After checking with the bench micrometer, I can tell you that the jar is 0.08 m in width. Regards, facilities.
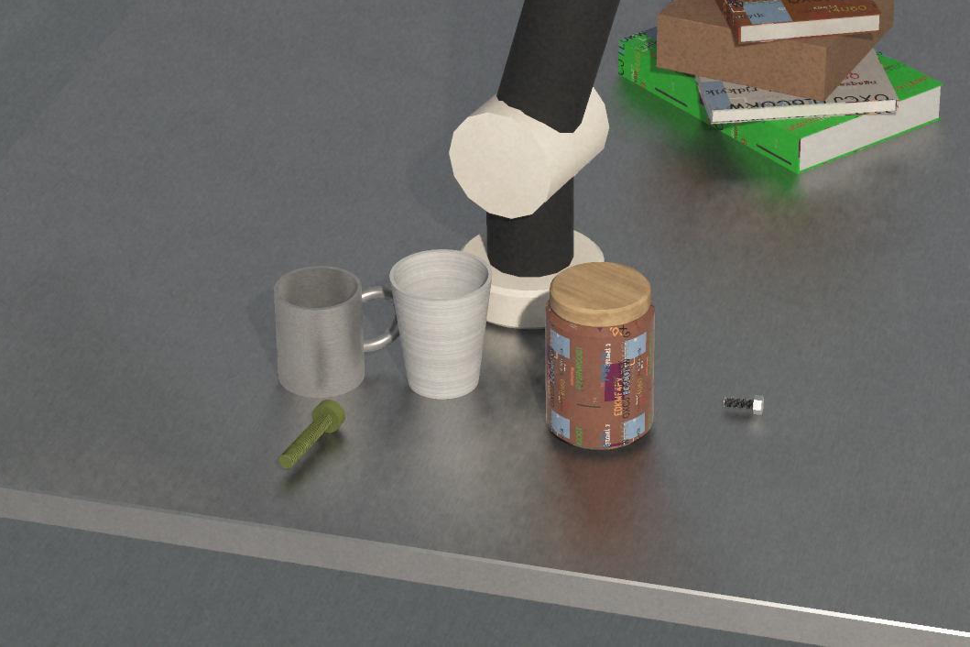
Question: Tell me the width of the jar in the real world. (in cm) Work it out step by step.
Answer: True span = 8.0 cm (as stated)
So the width is 8.0 cm.
